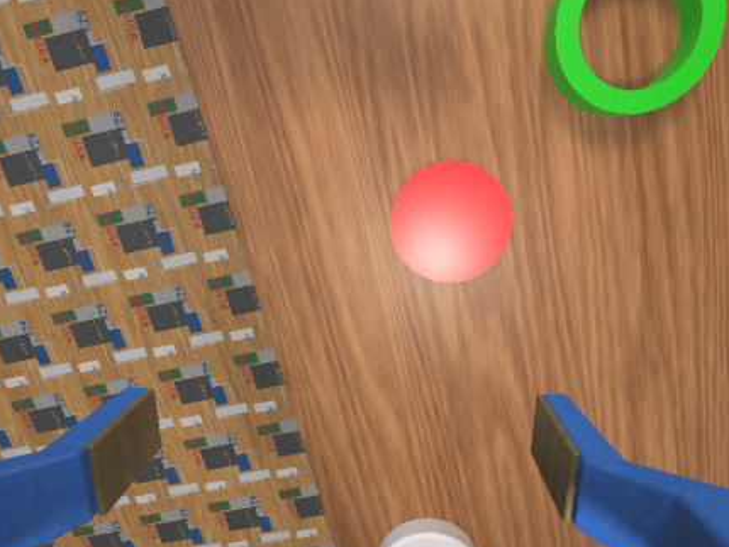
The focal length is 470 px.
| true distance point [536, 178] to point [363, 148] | 12.7 cm |
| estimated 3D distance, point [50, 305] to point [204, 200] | 47.6 cm |
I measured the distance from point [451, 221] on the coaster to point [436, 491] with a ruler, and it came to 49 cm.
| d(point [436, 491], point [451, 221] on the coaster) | 49 cm |
